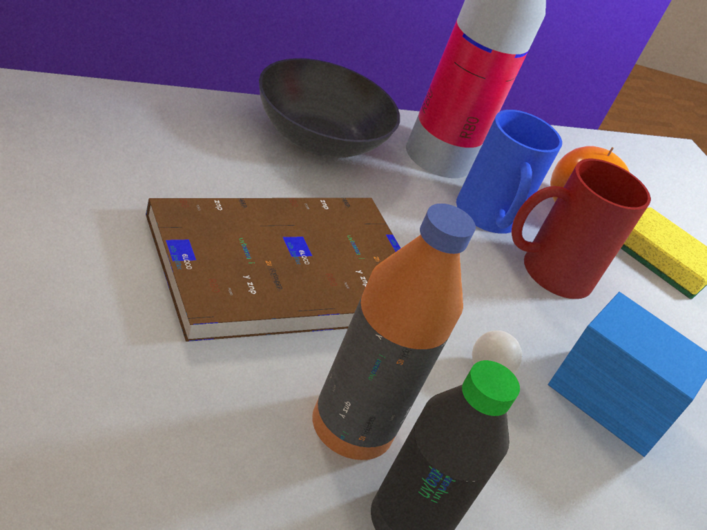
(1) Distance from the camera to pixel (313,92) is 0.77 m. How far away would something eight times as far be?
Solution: It works out to 6.16 m.
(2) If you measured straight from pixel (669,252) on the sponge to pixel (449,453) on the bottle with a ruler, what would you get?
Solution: Straight line: 0.402 m.
